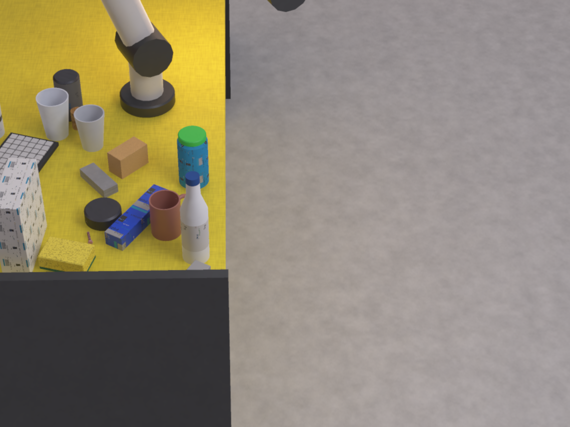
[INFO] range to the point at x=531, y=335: 3.46 m
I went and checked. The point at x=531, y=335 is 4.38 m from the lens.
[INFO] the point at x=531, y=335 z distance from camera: 4.38 m
